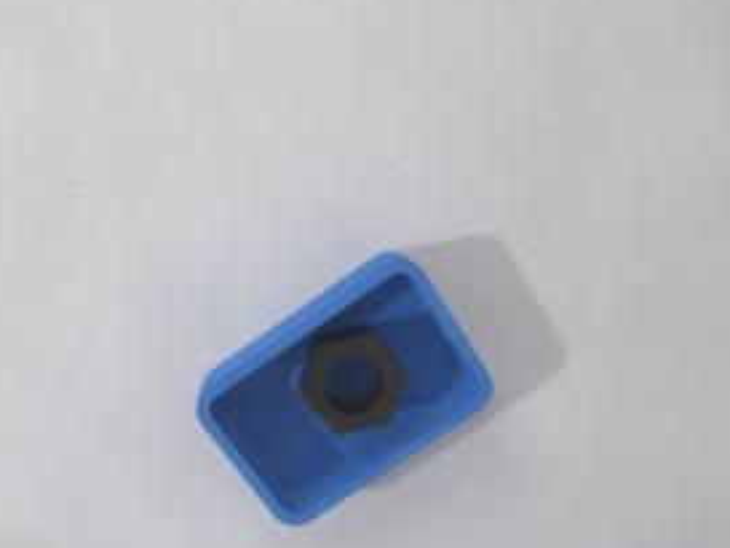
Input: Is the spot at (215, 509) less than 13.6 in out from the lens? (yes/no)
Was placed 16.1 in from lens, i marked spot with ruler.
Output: No
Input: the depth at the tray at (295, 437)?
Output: 16 in
